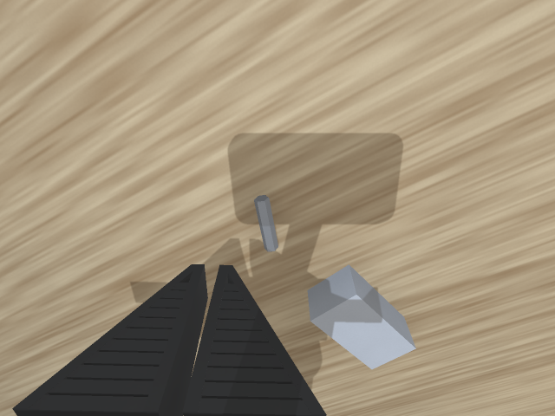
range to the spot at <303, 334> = 23 cm.
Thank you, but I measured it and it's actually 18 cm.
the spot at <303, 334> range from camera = 18 cm.
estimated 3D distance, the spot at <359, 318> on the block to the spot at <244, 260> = 5 cm.
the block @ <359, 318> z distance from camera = 15 cm.
